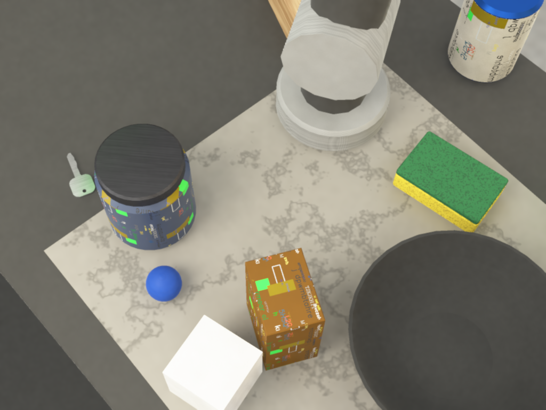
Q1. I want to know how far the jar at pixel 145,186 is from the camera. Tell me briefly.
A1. I'd say 665 millimeters.

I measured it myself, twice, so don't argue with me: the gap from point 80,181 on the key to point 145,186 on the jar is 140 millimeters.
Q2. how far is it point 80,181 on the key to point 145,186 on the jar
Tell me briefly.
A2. 140 millimeters, as you mentioned.

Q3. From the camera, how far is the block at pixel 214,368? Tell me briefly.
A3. The camera is 624 millimeters from the block at pixel 214,368.

